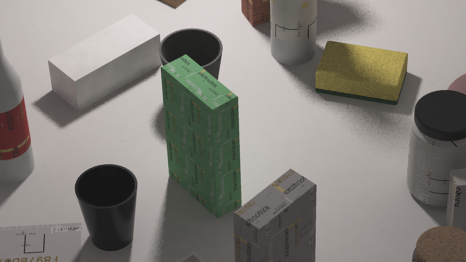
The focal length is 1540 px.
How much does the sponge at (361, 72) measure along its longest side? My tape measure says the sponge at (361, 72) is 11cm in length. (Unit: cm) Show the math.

True size ≈ 11.0 cm, as given
Answer: 11.0 cm
